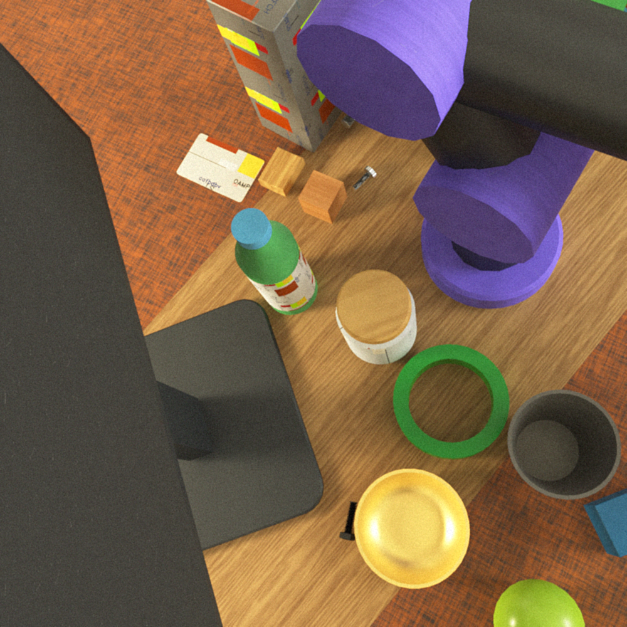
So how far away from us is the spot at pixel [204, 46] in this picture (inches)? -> 30.9
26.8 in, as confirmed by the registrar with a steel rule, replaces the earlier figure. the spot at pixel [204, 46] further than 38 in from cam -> nope
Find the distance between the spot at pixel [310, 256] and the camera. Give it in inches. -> 23.7
